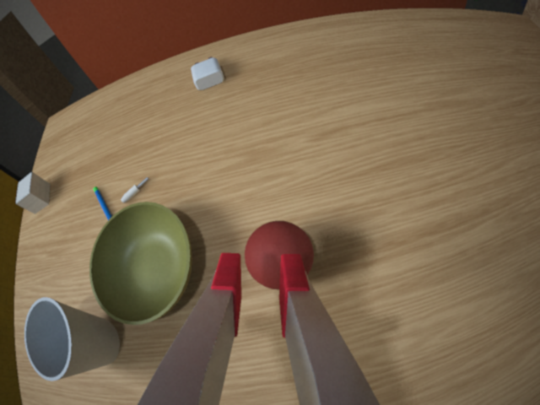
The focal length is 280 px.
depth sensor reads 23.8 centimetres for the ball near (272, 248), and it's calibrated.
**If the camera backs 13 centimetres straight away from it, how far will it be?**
36.8 centimetres

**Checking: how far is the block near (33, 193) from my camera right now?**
36.5 centimetres

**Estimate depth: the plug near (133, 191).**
36.2 centimetres

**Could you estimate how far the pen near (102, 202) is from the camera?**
36.7 centimetres

